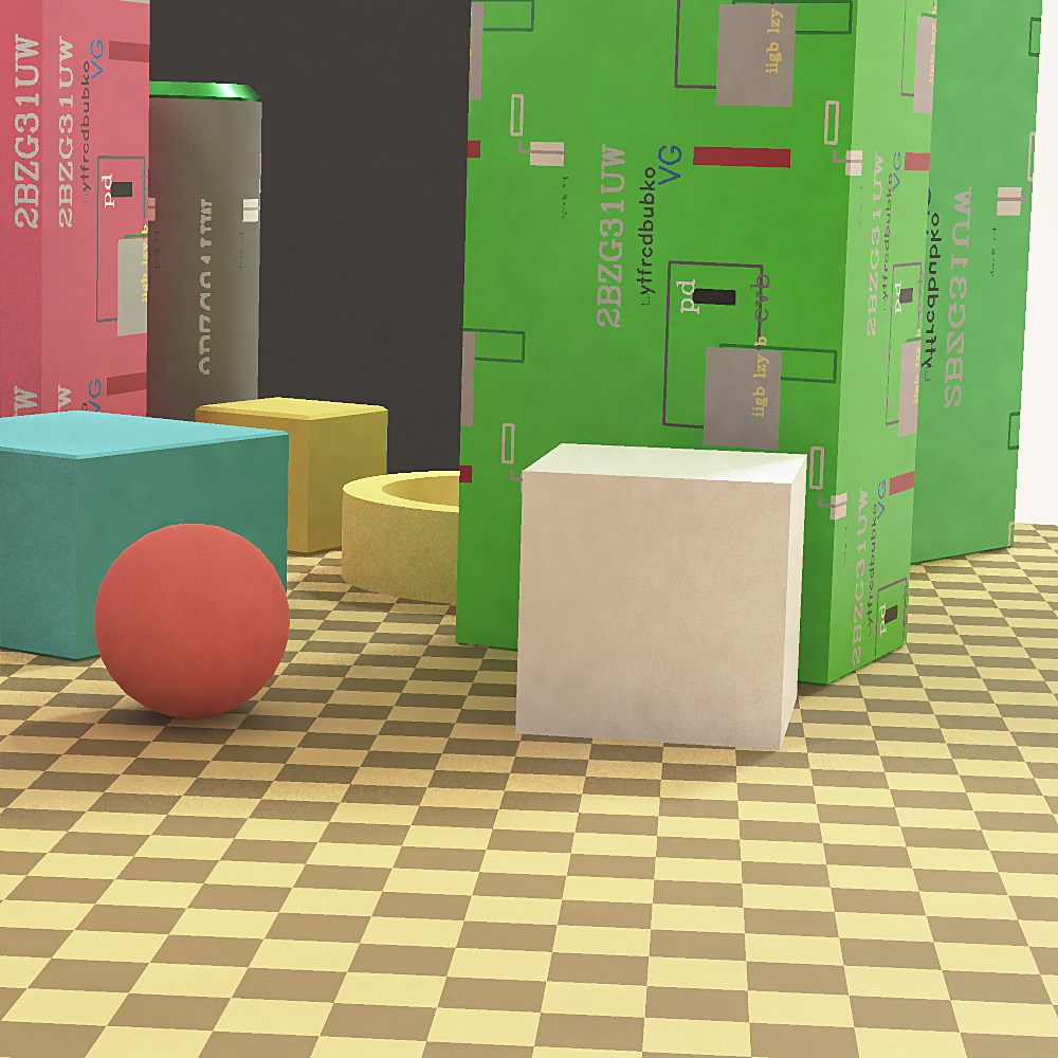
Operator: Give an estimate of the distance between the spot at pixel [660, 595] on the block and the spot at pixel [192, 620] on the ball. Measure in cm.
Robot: Around 9.3 centimeters.
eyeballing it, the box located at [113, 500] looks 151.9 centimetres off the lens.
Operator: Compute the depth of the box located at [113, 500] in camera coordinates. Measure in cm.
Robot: It's 62.1 centimeters away.
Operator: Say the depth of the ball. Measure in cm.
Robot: I'd estimate 54 centimeters.
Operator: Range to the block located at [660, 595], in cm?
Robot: 54.6 centimeters.
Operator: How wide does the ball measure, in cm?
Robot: Maybe 3.9 centimeters.
